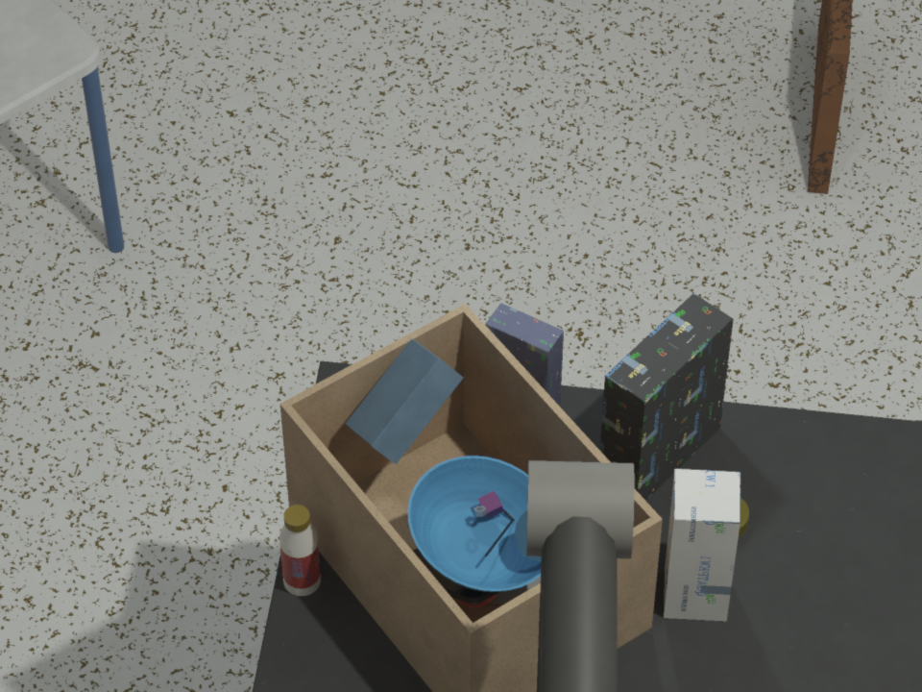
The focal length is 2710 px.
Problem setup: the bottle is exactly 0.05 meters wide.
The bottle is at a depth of 3.71 meters.
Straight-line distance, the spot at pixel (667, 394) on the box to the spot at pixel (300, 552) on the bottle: 0.55 meters.
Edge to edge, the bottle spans 0.05 meters.
